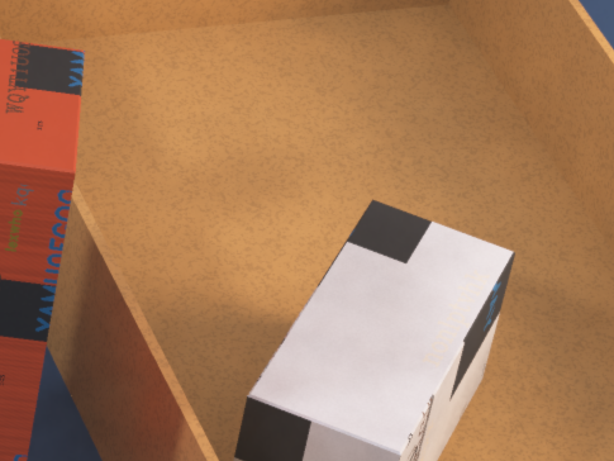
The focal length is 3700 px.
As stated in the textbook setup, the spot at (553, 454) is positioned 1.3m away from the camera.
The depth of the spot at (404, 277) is 1.3m.
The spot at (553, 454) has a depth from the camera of 1.3m.
